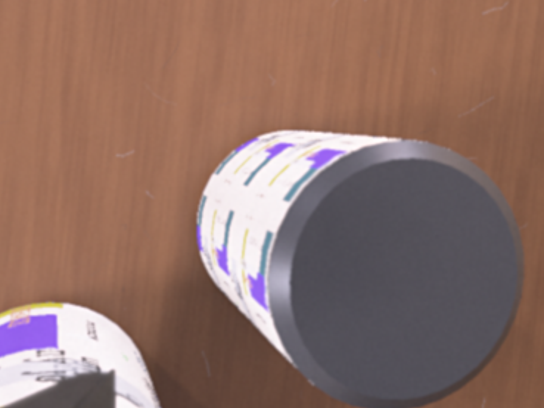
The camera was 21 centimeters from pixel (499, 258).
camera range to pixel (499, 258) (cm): 21
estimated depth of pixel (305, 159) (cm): 22.3
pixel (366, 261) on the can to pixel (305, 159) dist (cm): 3.2
